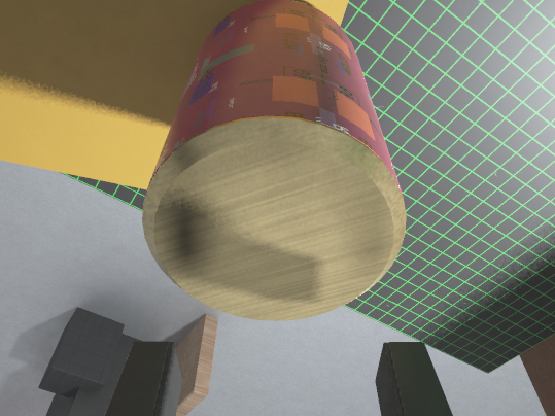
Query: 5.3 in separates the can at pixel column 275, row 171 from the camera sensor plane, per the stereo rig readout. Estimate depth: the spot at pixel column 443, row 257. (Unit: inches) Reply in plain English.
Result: Depth: 13 in.
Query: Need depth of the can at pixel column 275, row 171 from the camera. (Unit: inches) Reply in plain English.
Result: It's 5.3 in away.
